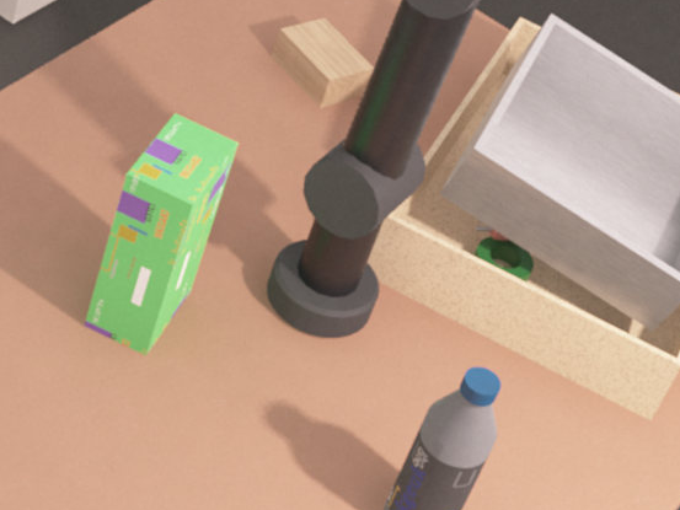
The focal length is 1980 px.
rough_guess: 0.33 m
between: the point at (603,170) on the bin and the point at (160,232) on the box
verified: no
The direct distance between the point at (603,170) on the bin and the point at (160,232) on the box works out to 0.51 m.
